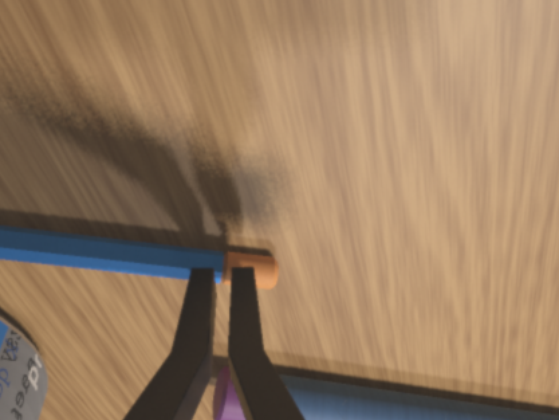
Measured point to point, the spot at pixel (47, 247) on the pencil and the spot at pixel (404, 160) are 77 millimetres apart.
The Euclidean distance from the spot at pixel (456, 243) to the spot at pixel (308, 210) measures 37 millimetres.
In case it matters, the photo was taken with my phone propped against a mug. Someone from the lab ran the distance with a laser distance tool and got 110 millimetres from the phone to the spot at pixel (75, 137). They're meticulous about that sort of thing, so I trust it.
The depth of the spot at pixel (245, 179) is 119 millimetres.
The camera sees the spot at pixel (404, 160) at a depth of 117 millimetres.
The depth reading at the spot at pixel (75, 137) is 110 millimetres.
